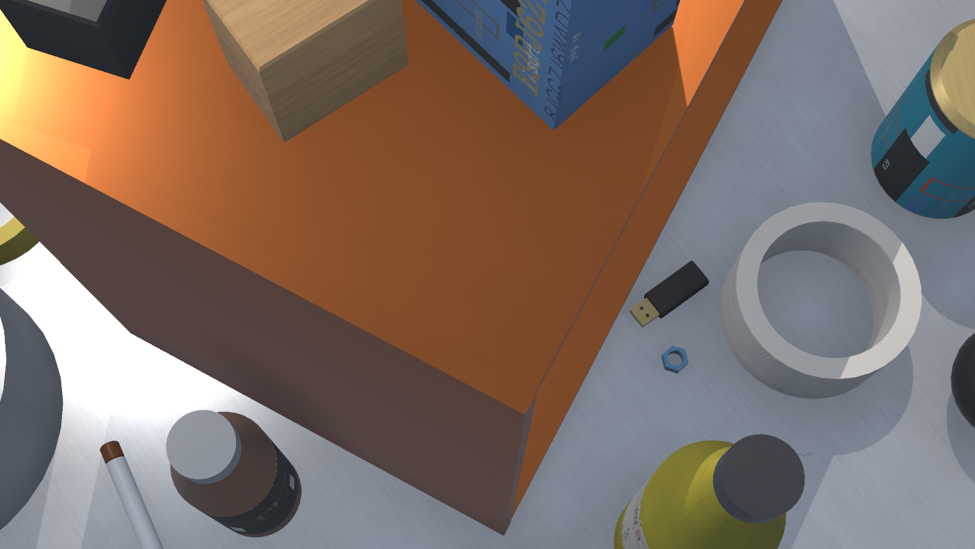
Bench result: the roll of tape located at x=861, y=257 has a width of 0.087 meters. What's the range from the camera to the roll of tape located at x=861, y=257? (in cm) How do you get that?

Real size ≈ 8.7 cm (as stated)
Opposite edges: (738, 360), (897, 237)
Apparent size = √((897 - 738)² + (360 - 237)²) = 201 px
Focal length ≈ 1260 px
Depth = focal length × real size / apparent size = 1260 × 8.7 / 201 = 54.5 cm
